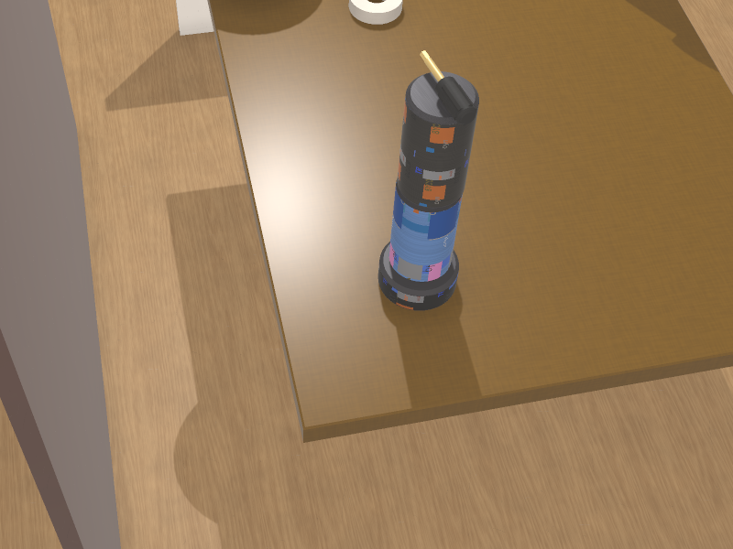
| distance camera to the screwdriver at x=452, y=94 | 99 centimeters |
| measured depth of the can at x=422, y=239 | 113 centimeters |
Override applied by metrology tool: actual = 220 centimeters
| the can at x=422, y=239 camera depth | 220 centimeters |
